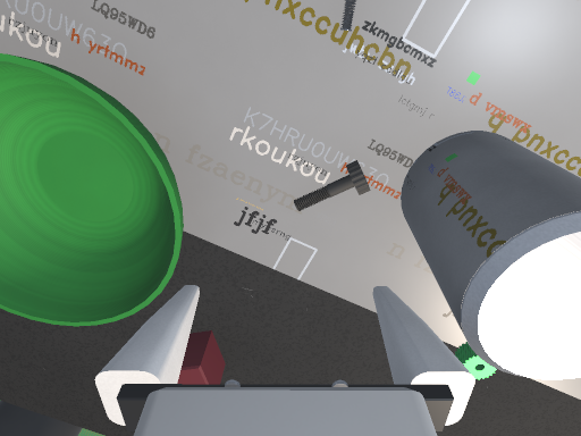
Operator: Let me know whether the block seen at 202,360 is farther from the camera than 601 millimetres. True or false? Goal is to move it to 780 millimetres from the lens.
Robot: false
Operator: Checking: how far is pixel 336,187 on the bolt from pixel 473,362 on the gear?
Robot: 171 millimetres
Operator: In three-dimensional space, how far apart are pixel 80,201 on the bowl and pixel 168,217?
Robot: 65 millimetres
